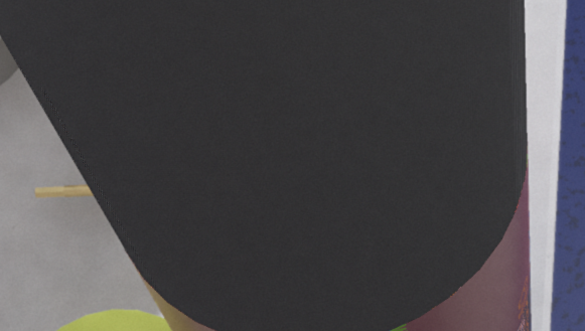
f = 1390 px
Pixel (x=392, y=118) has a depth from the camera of 20.7 cm.
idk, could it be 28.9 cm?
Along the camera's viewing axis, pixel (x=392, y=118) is 20.7 cm out.
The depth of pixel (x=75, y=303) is 45.7 cm.
